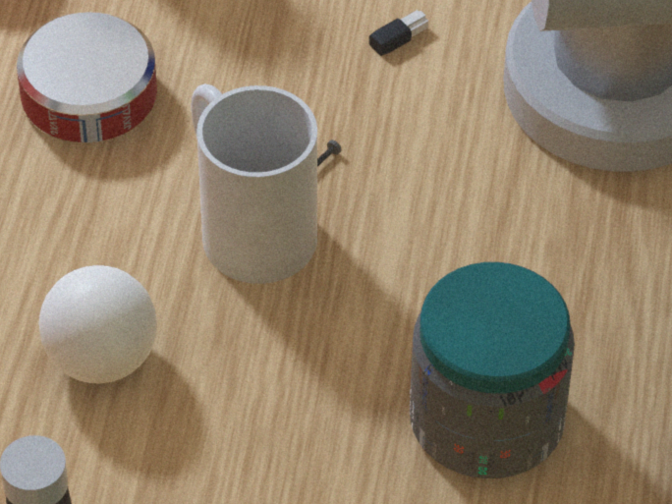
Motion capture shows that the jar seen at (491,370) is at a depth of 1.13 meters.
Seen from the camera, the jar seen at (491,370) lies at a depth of 1.13 meters.
